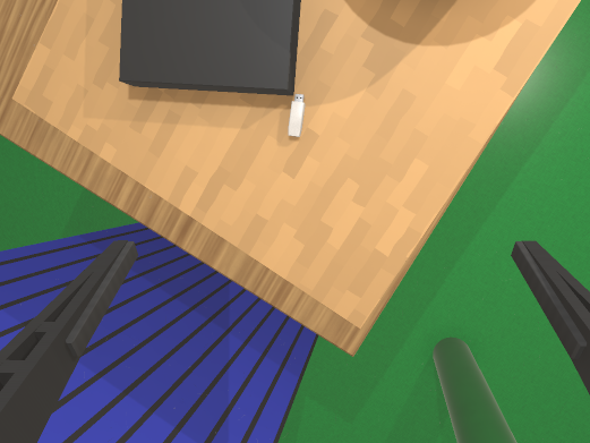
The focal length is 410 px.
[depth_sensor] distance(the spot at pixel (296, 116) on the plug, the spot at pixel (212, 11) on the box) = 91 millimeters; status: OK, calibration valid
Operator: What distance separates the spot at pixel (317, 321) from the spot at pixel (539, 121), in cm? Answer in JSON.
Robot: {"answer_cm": 66.7}
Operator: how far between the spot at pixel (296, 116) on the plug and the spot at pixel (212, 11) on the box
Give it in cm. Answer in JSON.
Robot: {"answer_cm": 9.1}
